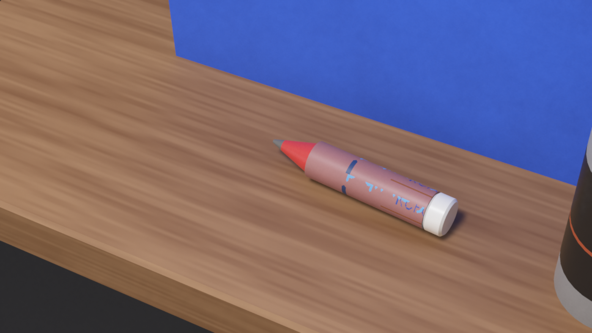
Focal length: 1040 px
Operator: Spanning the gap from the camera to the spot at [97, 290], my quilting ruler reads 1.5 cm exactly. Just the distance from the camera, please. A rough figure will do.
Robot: That 1.5 cm doesn't fit this picture. I'd estimate 1.47 m.
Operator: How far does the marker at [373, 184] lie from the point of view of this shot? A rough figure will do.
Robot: approx. 0.43 m
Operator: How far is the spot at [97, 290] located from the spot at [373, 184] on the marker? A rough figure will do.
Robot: approx. 1.1 m
